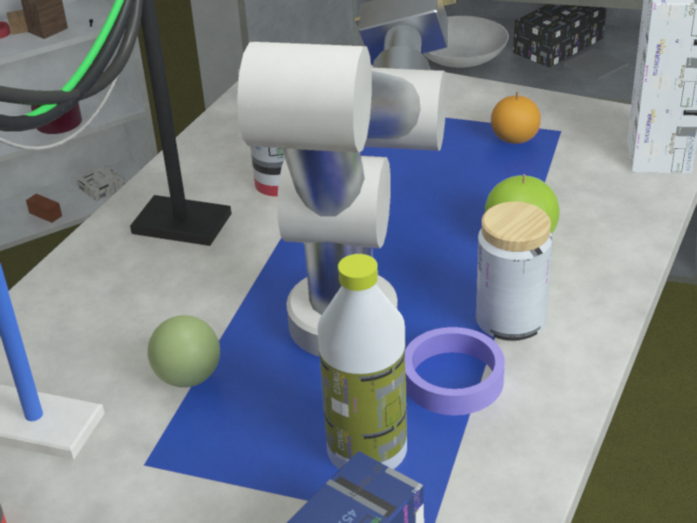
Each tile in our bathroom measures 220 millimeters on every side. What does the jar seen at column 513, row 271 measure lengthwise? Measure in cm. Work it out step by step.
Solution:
Distance ~ 108.1 cm
Endpoints: (511, 340), (516, 202)
Size in the image = sqrt((516 - 511)**2 + (340 - 202)**2) = 138 px
Focal length ~ 1150 px
Physical size = distance * size in the image / focal length = 108.1 * 138 / 1150 = 13.0 cm
